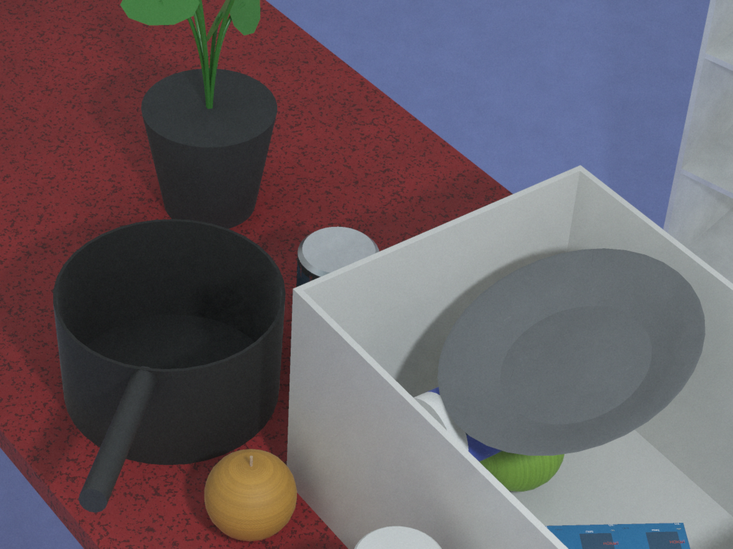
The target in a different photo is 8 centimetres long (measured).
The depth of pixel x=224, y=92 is 180 centimetres.
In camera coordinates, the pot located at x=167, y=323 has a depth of 171 centimetres.
